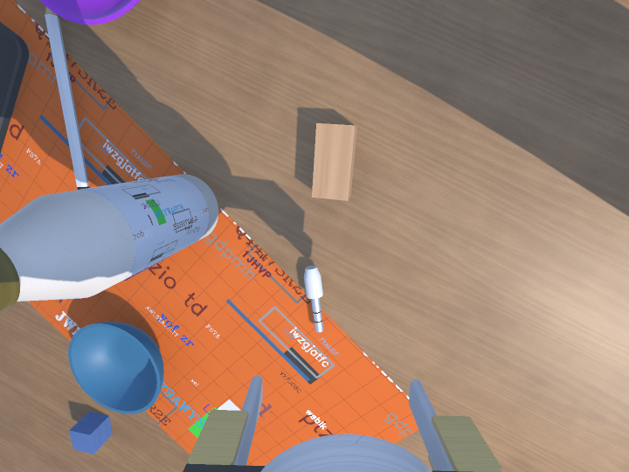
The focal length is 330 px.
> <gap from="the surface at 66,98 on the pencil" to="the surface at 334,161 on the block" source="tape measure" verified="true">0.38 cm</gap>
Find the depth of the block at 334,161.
Roughly 20.4 cm
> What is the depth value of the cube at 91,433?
Roughly 31.5 cm
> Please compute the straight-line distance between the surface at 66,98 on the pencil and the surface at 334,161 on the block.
That 0.38 cm doesn't fit this picture. I'd estimate 20.6 cm.
